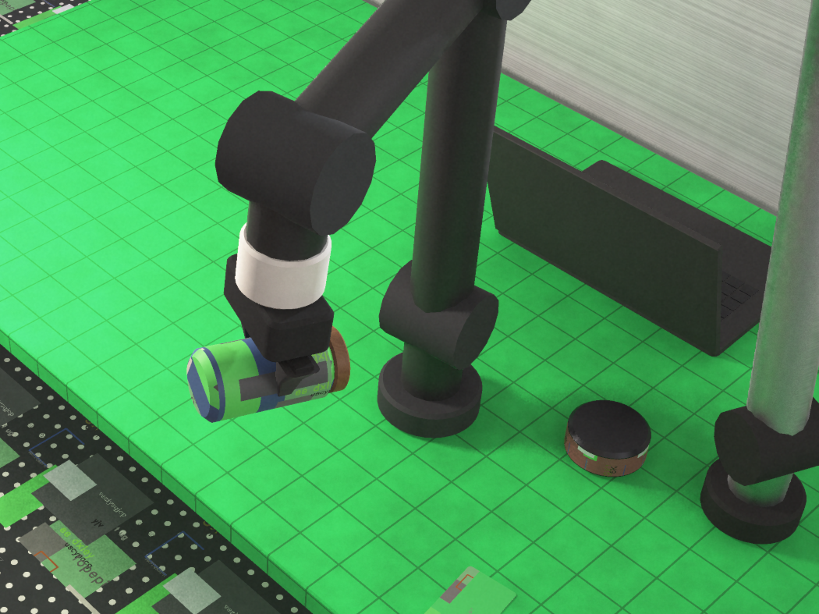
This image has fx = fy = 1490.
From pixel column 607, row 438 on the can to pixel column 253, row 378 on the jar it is 46 cm.
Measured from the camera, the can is 152 cm away.
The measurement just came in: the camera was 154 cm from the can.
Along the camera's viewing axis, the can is 154 cm out.
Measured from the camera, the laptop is 164 cm away.
